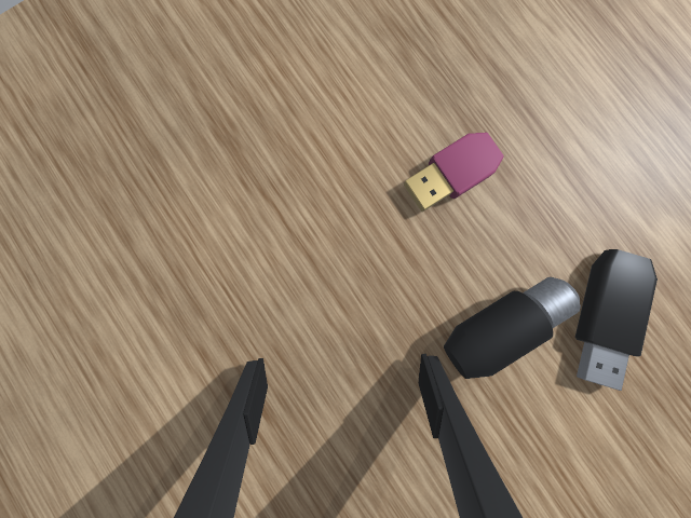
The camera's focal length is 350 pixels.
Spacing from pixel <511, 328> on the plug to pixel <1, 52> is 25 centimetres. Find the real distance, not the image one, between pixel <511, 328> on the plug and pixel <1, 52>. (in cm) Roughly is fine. 25 centimetres
